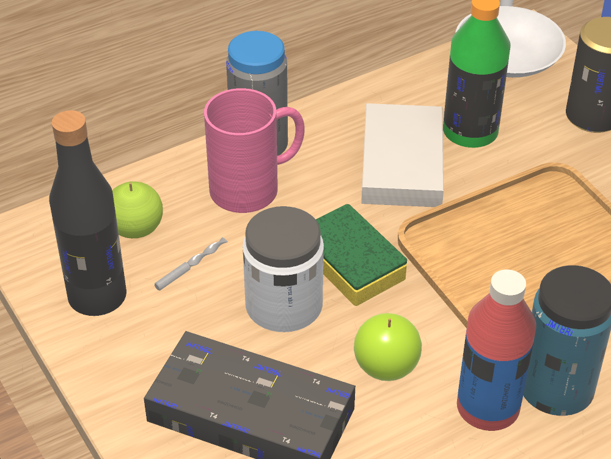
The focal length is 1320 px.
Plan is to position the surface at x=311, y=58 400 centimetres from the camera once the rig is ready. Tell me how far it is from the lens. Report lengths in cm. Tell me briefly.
The surface at x=311, y=58 sits 307 centimetres from the camera.
